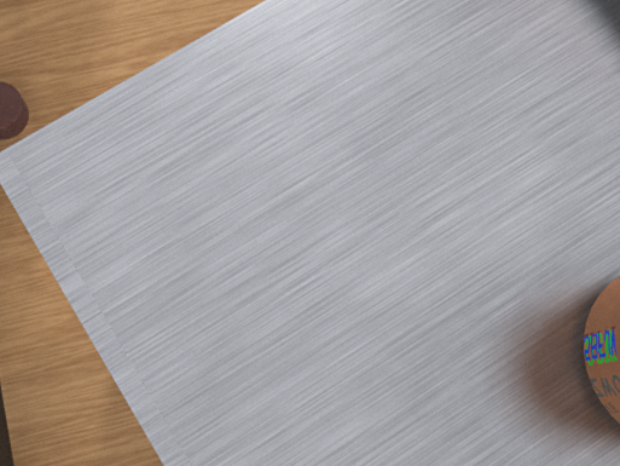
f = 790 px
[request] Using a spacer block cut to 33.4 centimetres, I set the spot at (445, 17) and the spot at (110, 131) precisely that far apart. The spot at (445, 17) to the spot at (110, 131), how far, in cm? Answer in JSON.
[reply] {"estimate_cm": 33.4}
